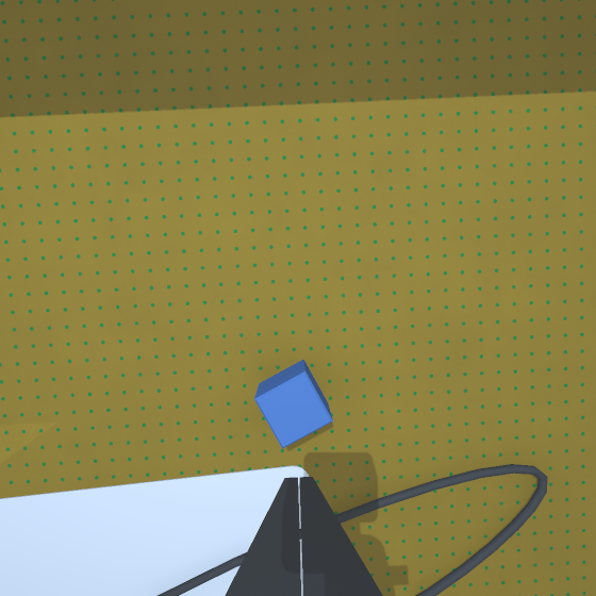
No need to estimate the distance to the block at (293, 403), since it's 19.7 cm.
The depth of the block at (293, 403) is 19.7 cm.
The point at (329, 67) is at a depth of 21.9 cm.
